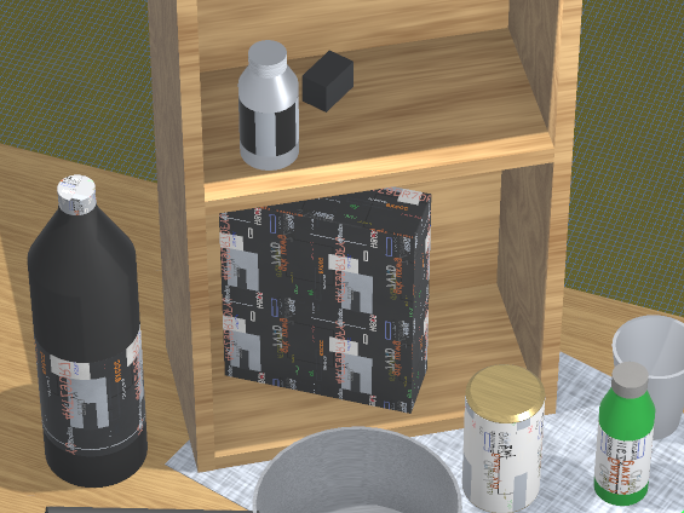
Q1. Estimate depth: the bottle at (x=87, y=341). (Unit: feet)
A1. 9.2 feet.

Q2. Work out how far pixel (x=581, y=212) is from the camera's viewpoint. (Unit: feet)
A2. 13.3 feet.

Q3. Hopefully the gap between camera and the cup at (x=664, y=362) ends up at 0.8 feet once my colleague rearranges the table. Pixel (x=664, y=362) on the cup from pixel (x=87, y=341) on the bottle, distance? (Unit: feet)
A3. 1.7 feet.

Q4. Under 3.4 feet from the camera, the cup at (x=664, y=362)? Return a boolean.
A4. False

